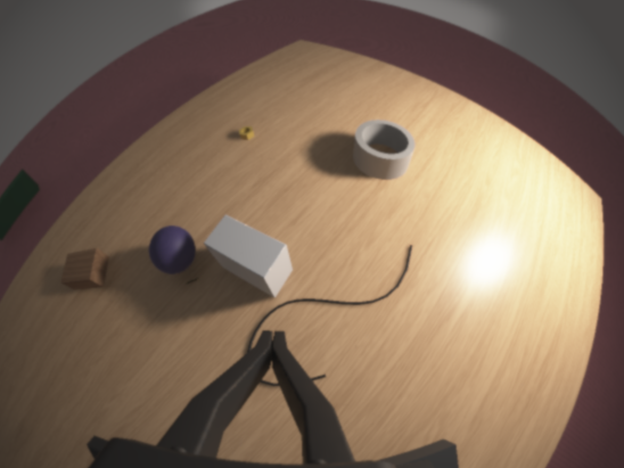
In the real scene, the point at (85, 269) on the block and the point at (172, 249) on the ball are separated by 19 centimetres, point to point.
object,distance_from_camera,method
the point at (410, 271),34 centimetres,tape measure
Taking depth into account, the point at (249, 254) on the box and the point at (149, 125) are 187 centimetres apart.
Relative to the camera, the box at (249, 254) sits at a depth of 28 centimetres.
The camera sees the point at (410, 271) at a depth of 34 centimetres.
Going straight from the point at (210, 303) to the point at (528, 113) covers 262 centimetres.
